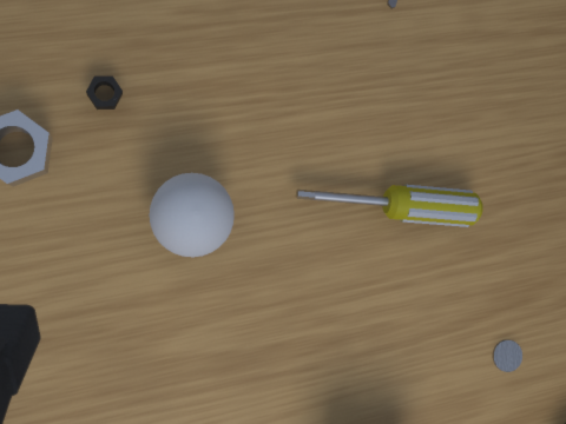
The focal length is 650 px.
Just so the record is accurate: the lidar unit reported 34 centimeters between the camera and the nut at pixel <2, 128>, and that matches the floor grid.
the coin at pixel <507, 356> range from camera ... 42 centimeters.
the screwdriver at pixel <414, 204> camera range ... 39 centimeters.
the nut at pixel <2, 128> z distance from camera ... 34 centimeters.
